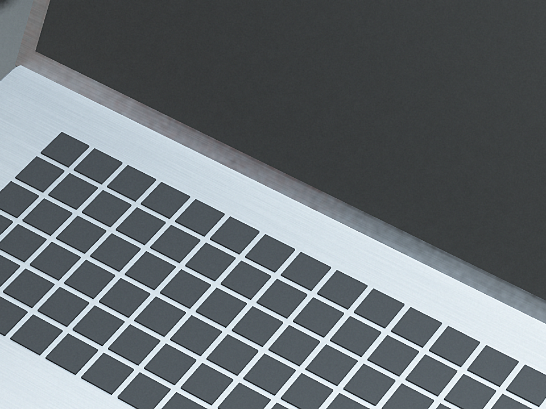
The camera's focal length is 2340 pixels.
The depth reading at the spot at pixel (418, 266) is 103 cm.
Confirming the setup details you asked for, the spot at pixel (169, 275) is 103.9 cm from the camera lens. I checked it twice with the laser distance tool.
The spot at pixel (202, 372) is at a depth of 100 cm.
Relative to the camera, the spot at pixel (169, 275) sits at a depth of 103.9 cm.
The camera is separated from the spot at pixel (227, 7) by 107.1 cm.
